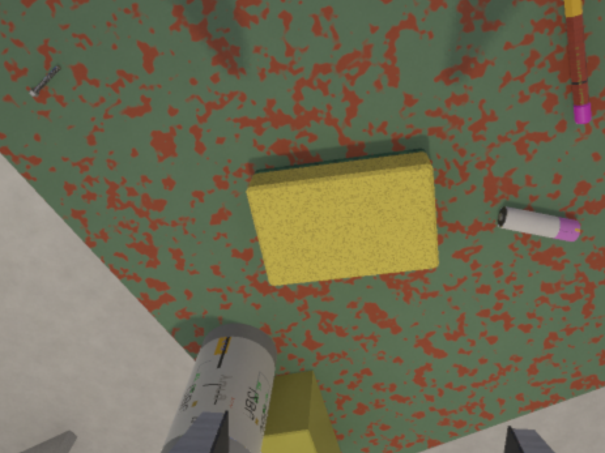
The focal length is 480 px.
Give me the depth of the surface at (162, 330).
161.7 centimeters
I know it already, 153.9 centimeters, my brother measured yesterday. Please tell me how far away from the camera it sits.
153.9 centimeters
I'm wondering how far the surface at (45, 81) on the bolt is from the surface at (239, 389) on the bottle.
21.3 centimeters
